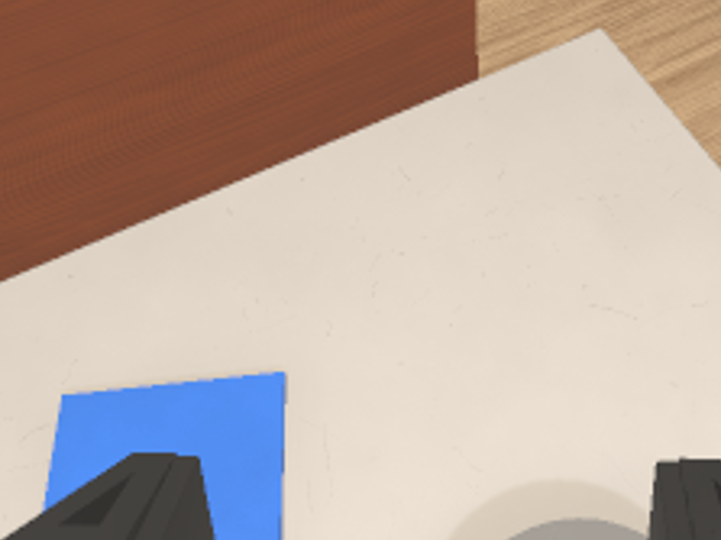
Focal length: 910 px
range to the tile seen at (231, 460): 0.38 m
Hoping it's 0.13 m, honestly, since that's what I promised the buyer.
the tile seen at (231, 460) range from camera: 0.38 m
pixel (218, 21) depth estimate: 0.59 m
